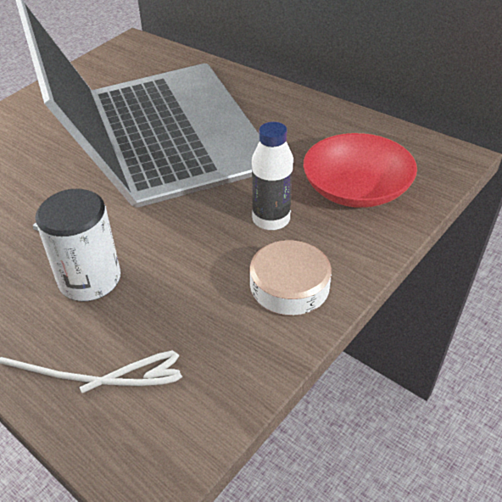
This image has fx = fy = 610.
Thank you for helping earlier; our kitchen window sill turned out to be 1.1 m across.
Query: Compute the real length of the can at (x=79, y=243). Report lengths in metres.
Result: 0.125 m
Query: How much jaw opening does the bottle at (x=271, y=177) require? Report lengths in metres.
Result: 0.045 m
